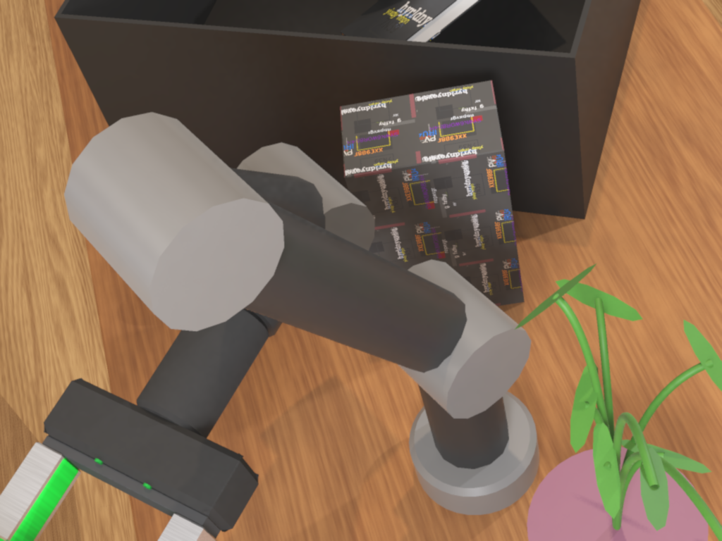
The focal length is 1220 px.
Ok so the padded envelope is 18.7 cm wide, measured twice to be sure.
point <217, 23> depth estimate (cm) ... 115.1
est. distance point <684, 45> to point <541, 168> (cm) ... 21.8
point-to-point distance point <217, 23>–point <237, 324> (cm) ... 53.9
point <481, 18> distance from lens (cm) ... 108.8
